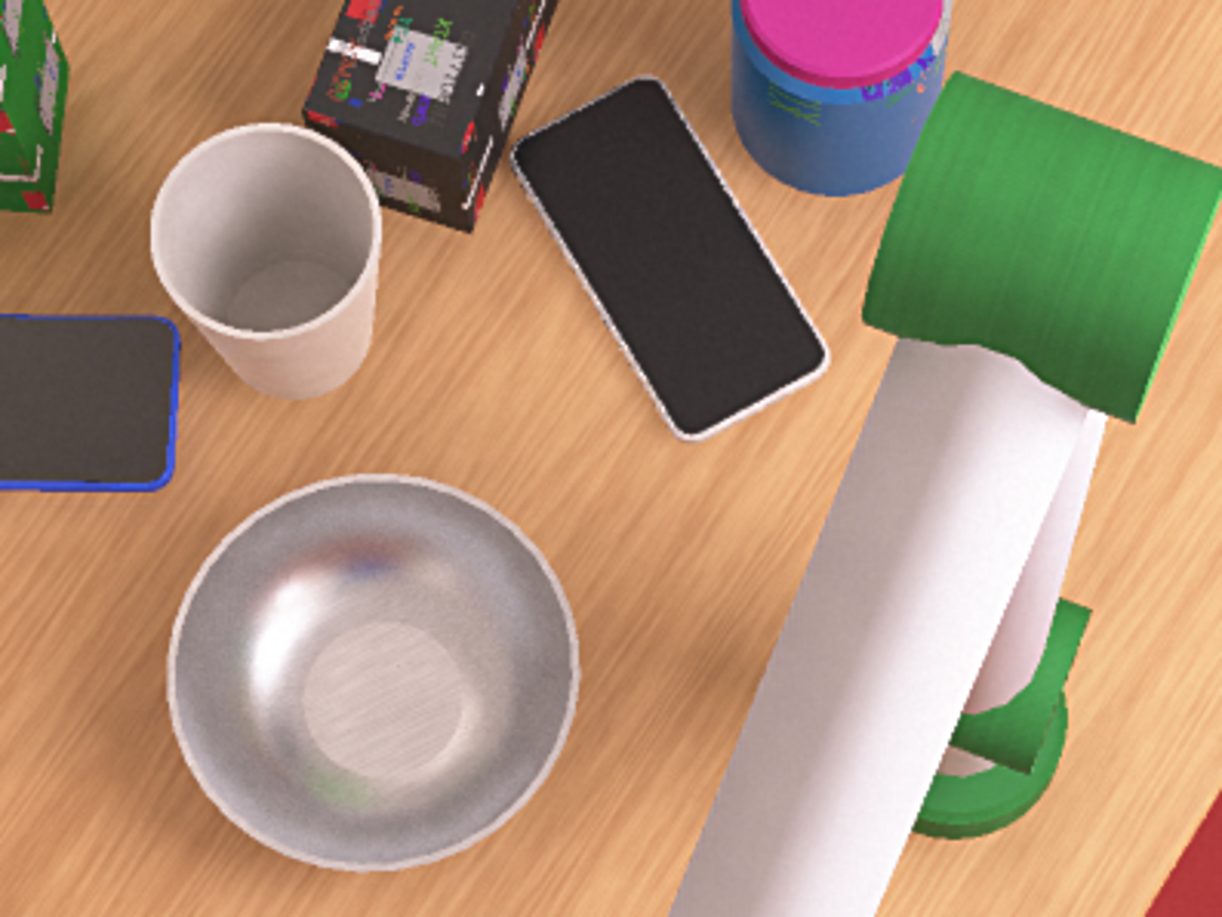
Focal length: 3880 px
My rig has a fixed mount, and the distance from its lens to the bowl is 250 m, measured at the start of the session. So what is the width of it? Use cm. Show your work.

250 m can't be right, so I'll go by the picture.
Depth ≈ 150.3 cm
Opposite edges: (167, 672), (577, 672)
Apparent size = 577 − 167 = 410 px
Real size = depth × apparent size ÷ focal length = 150.3 × 410 ÷ 3880 = 15.9 cm
